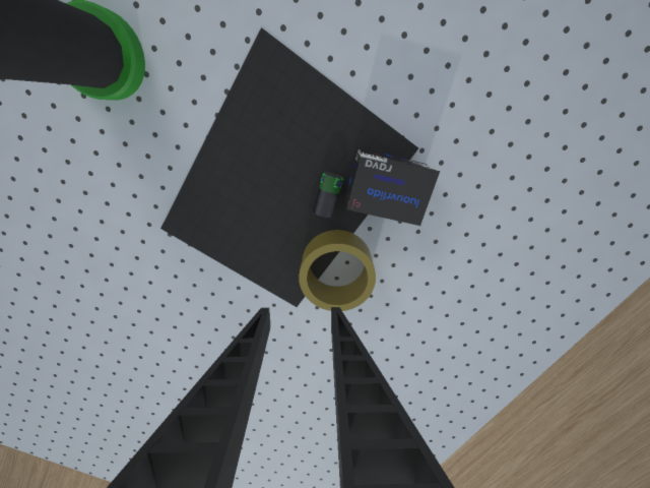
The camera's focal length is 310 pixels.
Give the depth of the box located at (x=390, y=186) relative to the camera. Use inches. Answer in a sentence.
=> The box located at (x=390, y=186) sits about 13.1 inches away.
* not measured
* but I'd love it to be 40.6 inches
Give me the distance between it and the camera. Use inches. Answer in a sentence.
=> The depth is 13.1 inches.
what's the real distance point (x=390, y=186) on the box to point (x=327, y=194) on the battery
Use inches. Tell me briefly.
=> About 3 inches, straight-line.
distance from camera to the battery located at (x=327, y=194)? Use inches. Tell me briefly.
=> About 14.5 inches from the camera.
